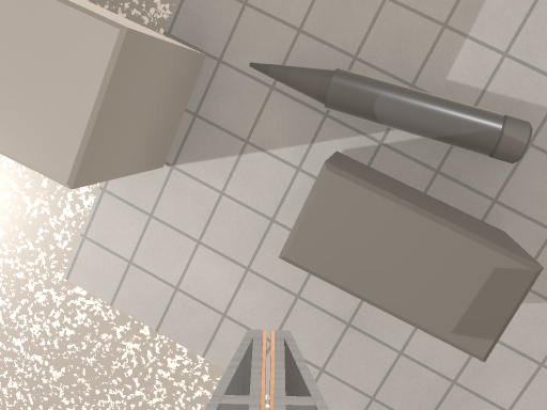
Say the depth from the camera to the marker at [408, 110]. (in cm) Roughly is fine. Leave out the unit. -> 16
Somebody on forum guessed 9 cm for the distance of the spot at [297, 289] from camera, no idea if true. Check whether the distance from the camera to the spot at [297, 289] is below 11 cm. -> no
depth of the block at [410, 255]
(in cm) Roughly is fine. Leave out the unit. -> 14
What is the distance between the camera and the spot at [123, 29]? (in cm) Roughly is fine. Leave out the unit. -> 13
